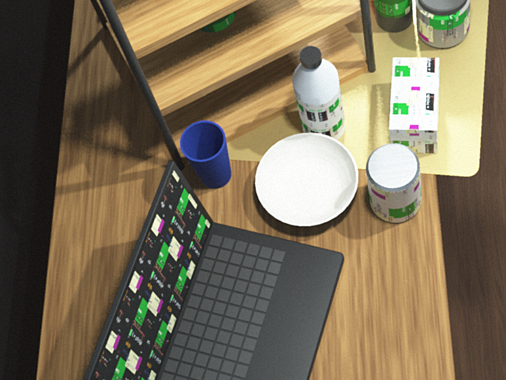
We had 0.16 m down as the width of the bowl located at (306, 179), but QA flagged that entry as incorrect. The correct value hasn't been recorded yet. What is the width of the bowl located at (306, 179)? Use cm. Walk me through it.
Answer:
Distance from the camera ≈ 159.7 cm
Edge pixels: (255, 179), (357, 179)
Size in the image = 357 - 255 = 102 px
Focal length ≈ 1100 px
Physical size = distance from the camera · size in the image / focal length = 159.7 · 102 / 1100 = 14.8 cm
